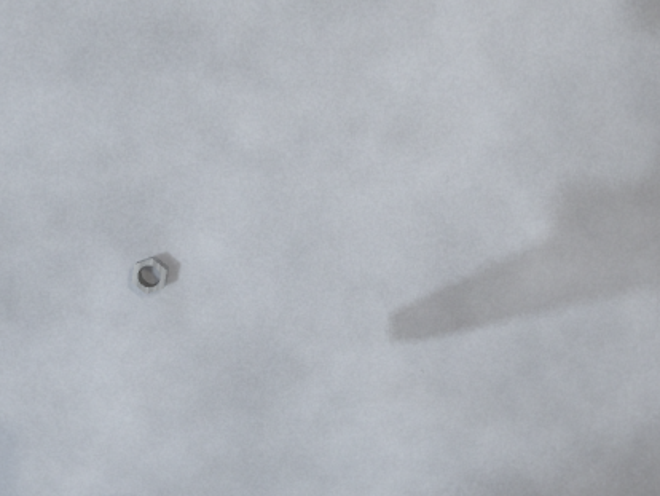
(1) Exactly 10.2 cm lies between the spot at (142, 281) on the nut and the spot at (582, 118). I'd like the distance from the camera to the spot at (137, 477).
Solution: Depth: 12 cm.
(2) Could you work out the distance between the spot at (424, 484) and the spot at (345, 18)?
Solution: Straight line: 10.9 cm.
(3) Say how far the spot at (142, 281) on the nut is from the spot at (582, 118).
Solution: I'll go with the given 10.2 cm.
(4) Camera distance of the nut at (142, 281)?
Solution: The depth is 11.1 cm.
